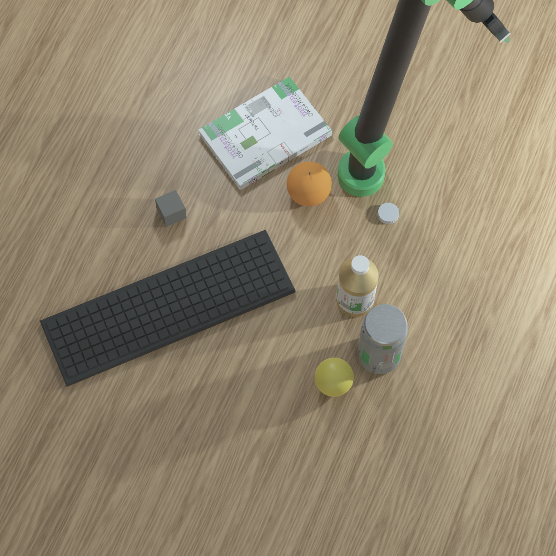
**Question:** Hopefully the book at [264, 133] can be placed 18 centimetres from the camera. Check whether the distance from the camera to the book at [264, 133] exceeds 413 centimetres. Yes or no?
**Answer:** No.

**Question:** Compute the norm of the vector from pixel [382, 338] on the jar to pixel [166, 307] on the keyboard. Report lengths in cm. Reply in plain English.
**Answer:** That's roughly 40 centimetres.

